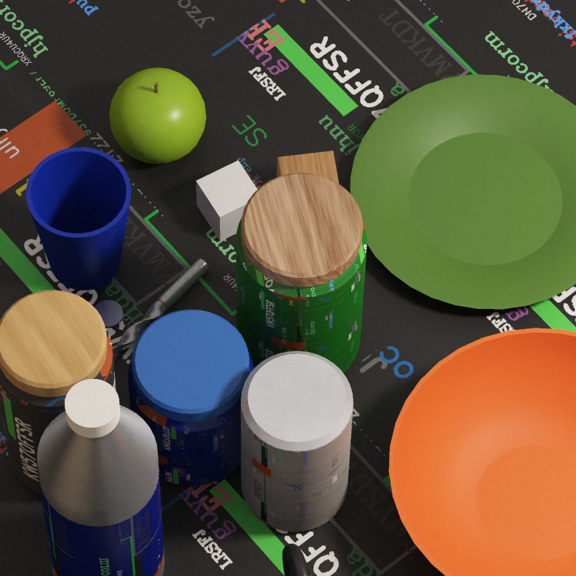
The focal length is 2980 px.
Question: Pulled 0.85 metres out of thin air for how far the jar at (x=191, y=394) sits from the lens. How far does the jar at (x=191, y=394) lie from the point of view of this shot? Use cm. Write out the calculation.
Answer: Physical span ≈ 6.8 cm
Edge pixels: (129, 389), (240, 404)
Apparent span = √((240 - 129)² + (404 - 389)²) = 112 px
Depth = focal length · physical span / apparent span = 2980 · 6.8 / 112 = 180.9 cm
